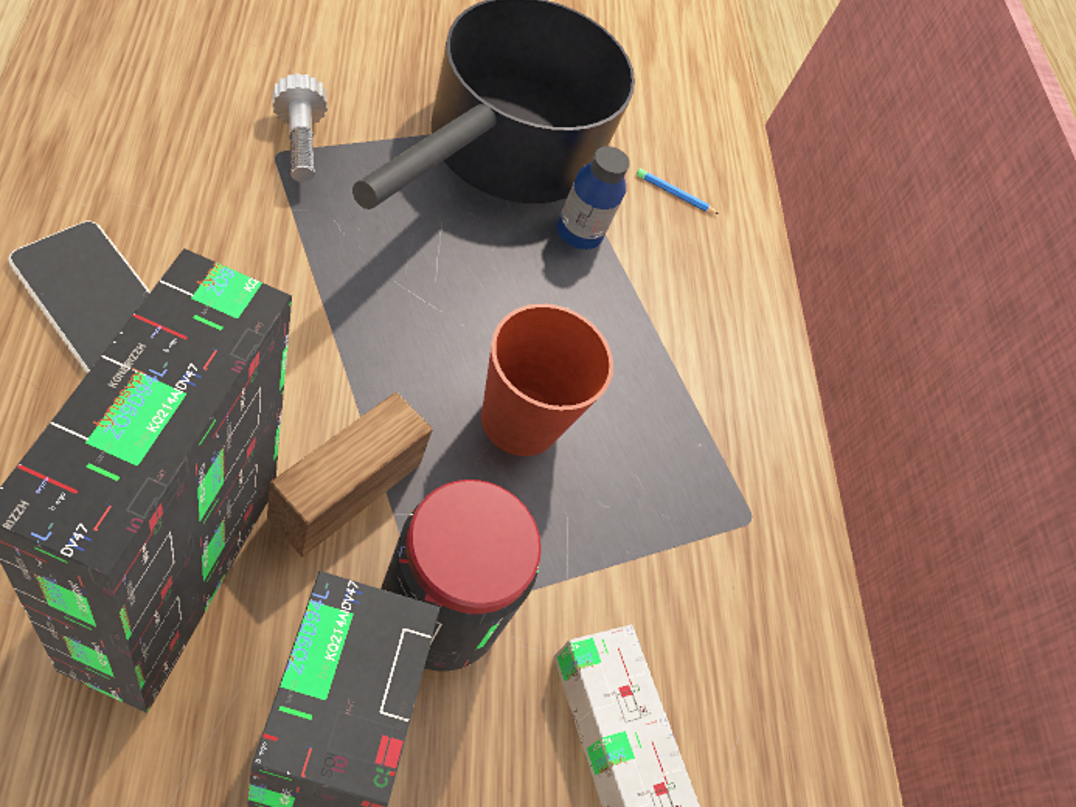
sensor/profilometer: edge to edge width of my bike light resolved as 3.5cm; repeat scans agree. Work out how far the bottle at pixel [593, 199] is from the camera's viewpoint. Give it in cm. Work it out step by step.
Real span ≈ 9.4 cm
Edges: (571, 243), (618, 149)
Apparent span = sqrt((618 - 571)^2 + (243 - 149)^2) = 105 px
Focal length ≈ 980 px
Distance from the camera = focal length * real span / apparent span = 980 * 9.4 / 105 = 87.7 cm
